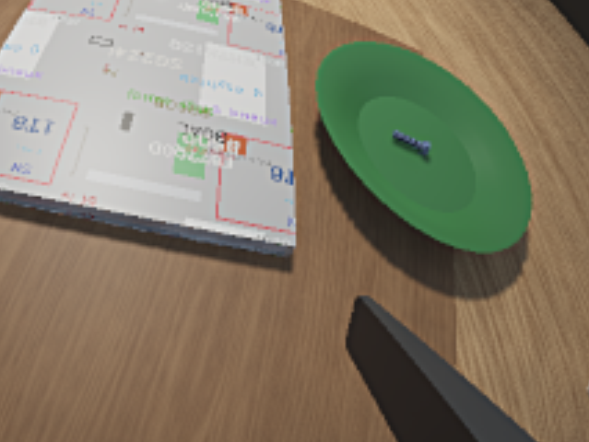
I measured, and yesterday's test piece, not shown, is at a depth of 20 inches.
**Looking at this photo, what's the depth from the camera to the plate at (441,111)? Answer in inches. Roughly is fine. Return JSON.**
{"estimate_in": 12}

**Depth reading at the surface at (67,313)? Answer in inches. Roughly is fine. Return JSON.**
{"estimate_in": 6}

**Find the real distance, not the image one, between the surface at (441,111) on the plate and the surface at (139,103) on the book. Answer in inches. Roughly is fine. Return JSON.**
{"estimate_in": 8}

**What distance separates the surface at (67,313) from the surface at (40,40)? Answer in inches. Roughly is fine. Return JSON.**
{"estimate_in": 6}

